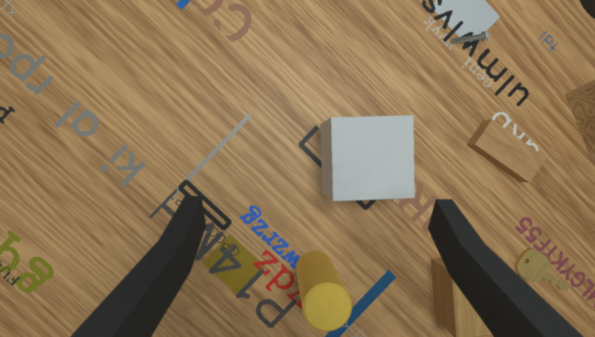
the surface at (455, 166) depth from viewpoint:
26.1 cm
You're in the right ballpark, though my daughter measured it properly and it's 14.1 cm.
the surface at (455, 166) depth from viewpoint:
14.1 cm
